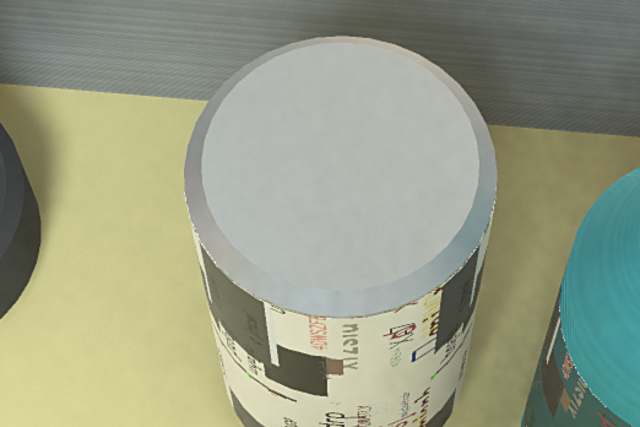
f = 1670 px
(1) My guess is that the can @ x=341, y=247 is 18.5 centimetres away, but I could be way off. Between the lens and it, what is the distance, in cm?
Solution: 33.9 centimetres
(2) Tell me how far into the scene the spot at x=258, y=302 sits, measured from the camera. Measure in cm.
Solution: 34.2 centimetres
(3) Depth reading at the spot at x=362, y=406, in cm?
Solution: 38.9 centimetres
